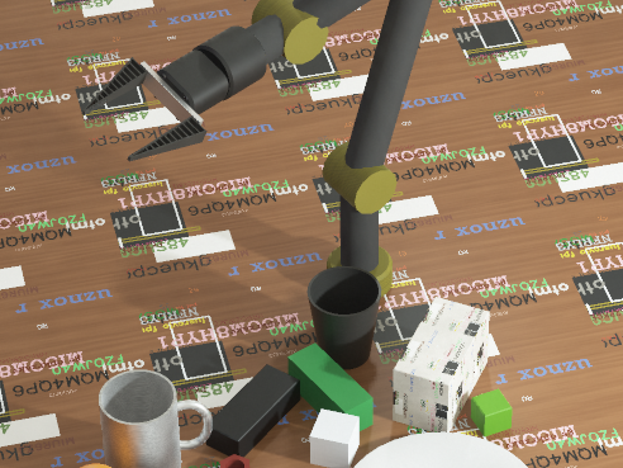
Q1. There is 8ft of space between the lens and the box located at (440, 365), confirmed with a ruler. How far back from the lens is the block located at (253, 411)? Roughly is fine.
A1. 8ft

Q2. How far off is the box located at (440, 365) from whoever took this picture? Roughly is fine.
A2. 8ft

